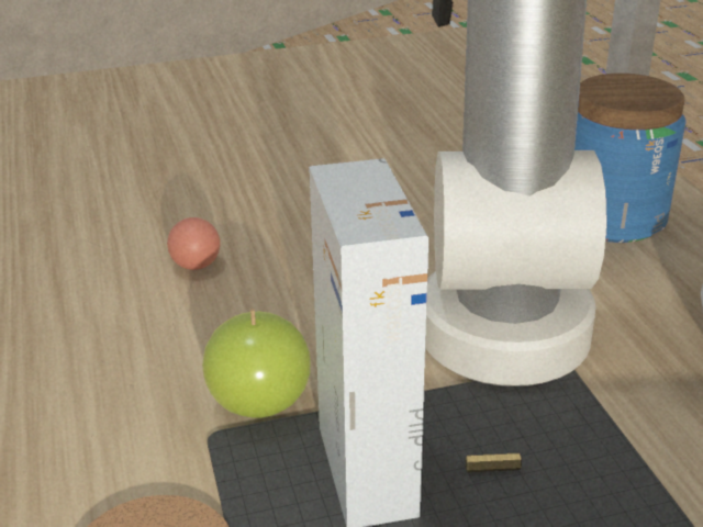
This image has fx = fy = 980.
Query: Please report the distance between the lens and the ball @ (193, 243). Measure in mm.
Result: Approximately 736mm.
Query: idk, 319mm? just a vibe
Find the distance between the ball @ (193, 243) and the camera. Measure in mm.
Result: 736mm.
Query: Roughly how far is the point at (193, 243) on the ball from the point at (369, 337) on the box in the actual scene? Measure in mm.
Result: That's roughly 302mm.
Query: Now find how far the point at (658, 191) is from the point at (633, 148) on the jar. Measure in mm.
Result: About 48mm, straight-line.
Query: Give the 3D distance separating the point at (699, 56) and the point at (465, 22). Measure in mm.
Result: Looks like 877mm.
